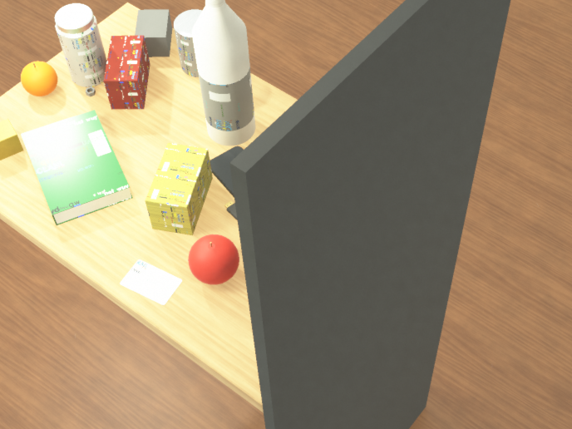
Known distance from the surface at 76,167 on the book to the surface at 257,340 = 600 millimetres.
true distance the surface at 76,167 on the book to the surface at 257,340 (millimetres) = 600
